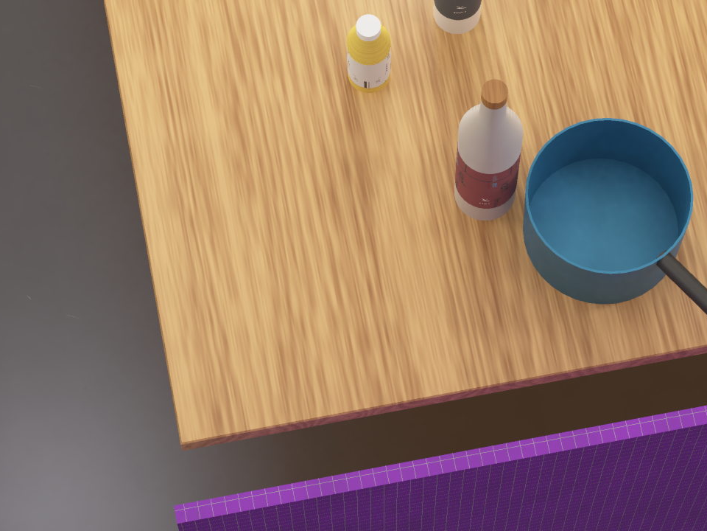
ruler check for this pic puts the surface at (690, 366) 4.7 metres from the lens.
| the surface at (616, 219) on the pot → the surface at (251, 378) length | 0.6 metres |
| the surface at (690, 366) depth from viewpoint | 4.7 metres |
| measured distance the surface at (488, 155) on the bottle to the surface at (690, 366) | 1.1 metres |
